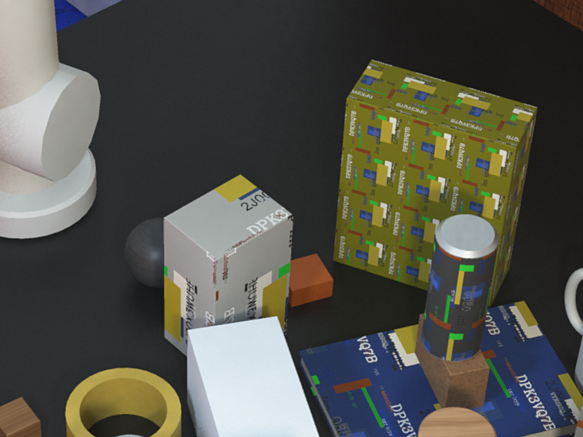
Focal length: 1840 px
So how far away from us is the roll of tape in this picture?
1.64 m.
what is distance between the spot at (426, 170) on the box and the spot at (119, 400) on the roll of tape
0.35 m.
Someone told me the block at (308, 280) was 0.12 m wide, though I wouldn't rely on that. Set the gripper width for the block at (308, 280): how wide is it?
0.04 m.
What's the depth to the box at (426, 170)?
1.67 m.
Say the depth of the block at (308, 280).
1.75 m.
